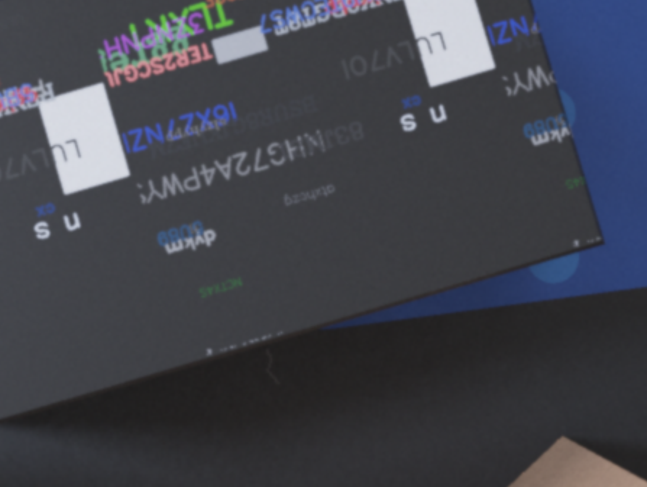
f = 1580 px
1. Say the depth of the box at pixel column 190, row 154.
27.9 cm
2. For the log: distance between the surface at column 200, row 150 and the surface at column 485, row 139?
5.1 cm
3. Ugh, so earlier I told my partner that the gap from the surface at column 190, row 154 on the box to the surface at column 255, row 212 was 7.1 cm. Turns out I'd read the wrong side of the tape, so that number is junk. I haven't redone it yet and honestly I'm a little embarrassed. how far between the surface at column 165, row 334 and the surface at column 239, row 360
6.8 cm
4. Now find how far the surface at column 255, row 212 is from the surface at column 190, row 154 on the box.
1.5 cm
